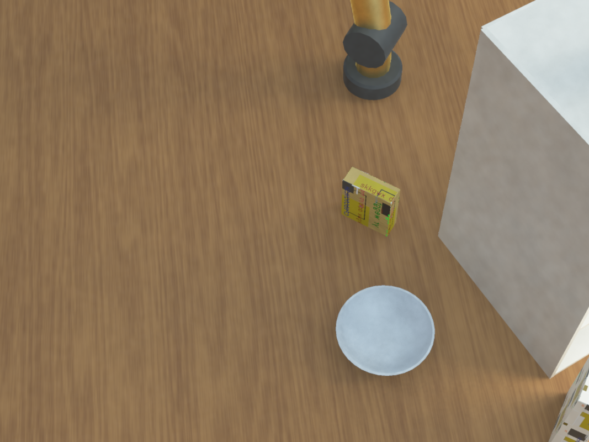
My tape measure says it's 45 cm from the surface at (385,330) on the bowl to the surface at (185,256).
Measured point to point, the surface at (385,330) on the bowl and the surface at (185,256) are 45 cm apart.
